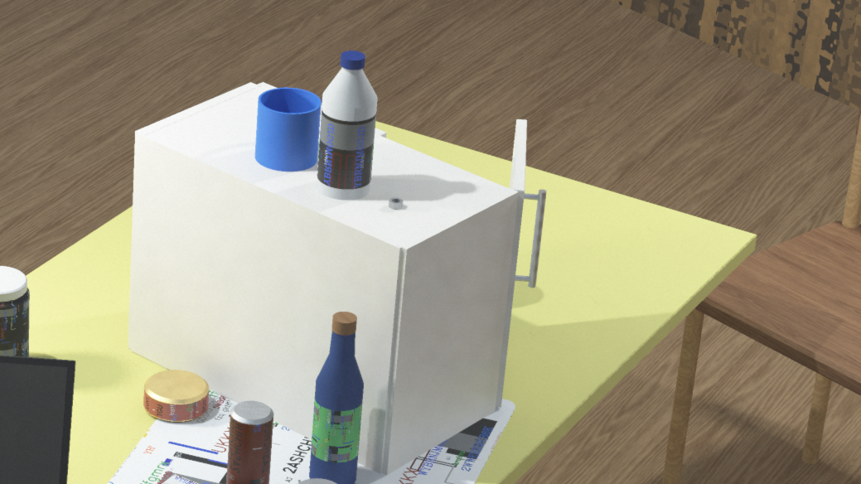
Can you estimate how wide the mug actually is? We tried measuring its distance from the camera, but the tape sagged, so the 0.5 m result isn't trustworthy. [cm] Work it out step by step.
Distance ~ 358.9 cm
Edge pixels: (256, 127), (318, 131)
Size in pixels = sqrt((318 - 256)**2 + (131 - 127)**2) = 62 px
Focal length ~ 2830 px
Actual size = distance * size in pixels / focal length = 358.9 * 62 / 2830 = 7.9 cm
